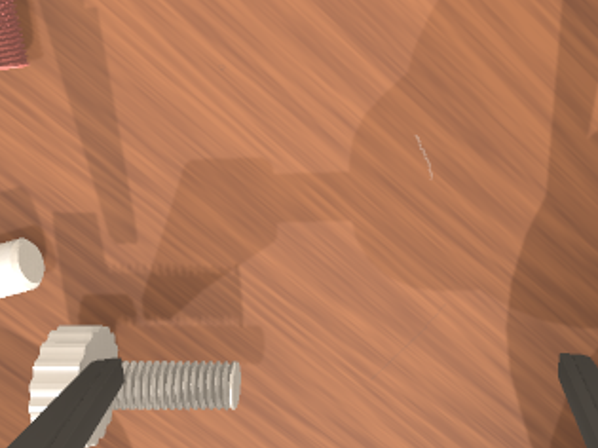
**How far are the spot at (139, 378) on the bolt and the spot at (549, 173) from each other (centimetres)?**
I'd say 9.4 cm.

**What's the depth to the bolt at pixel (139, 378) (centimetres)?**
Depth: 14.8 cm.

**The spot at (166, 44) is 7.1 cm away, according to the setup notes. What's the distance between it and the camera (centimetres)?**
That's 7.1 cm.

